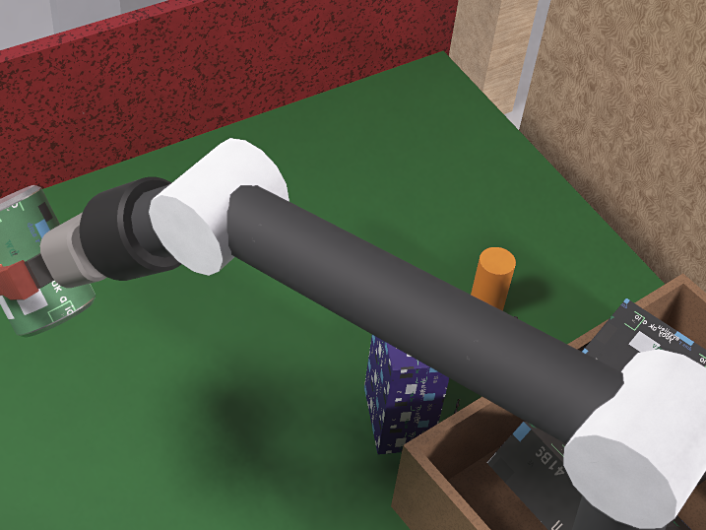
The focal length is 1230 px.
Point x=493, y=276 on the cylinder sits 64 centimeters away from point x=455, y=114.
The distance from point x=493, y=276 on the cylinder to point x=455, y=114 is 64 centimeters.
